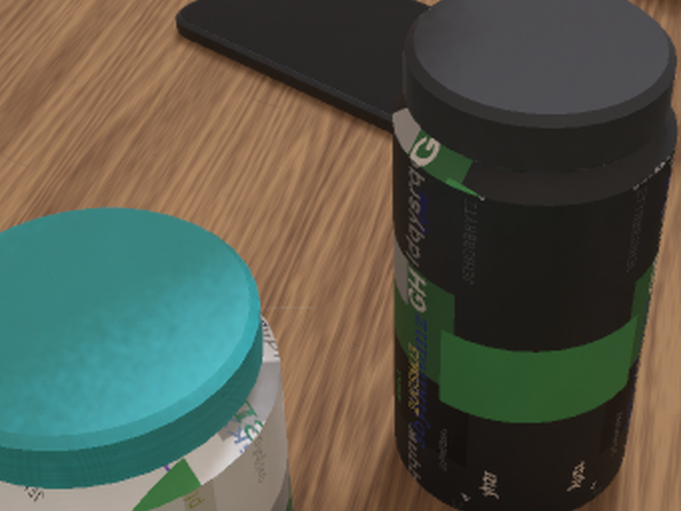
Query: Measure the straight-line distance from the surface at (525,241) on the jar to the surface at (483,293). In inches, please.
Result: 0.7 inches.
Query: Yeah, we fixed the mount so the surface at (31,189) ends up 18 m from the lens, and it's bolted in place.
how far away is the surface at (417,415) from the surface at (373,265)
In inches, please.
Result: 4 inches.
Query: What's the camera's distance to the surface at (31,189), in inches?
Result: That 18 m doesn't fit this picture. I'd estimate 18.4 inches.
